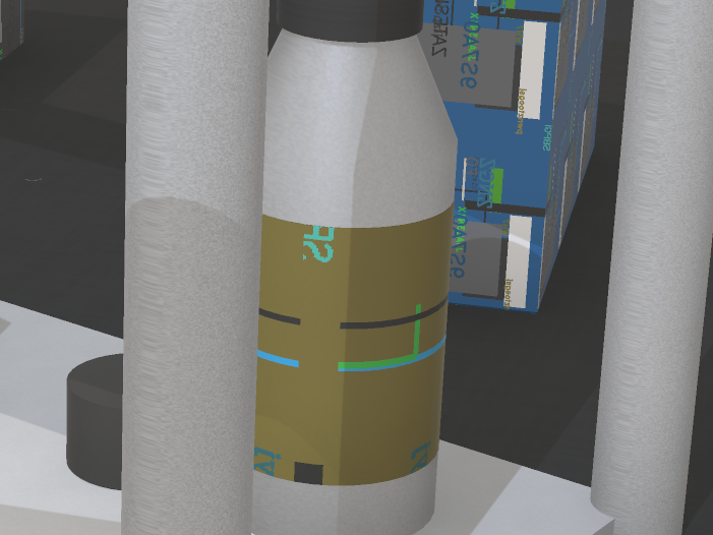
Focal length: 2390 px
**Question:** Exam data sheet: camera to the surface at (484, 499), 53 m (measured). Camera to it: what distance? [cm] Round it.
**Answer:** I think there's been a mix-up: it looks like 53 centimetres, not 53 m.

